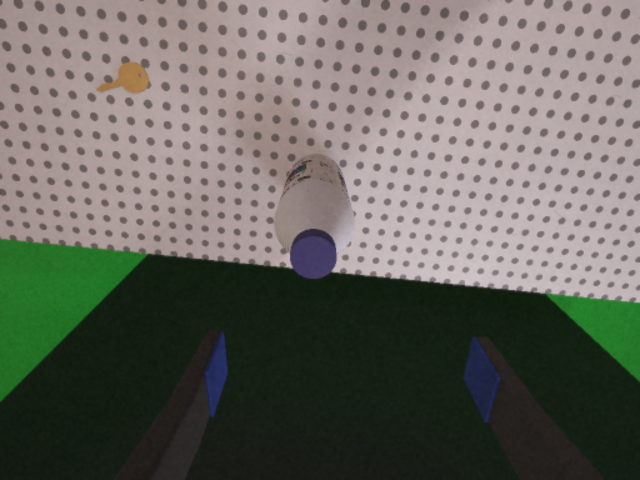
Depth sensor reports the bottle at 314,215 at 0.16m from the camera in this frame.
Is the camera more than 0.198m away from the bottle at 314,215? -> Nope.
